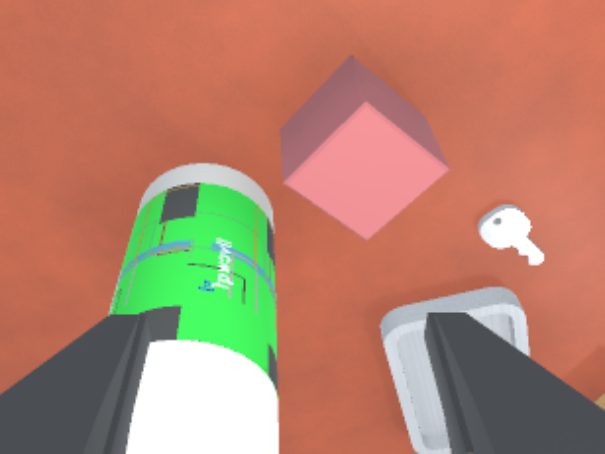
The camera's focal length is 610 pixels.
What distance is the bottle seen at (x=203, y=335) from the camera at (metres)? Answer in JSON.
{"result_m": 0.183}
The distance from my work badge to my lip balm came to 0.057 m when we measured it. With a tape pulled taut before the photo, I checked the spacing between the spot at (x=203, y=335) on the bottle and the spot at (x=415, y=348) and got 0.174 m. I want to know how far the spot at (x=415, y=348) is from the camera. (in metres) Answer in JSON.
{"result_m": 0.33}
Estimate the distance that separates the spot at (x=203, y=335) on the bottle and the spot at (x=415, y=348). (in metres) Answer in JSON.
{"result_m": 0.174}
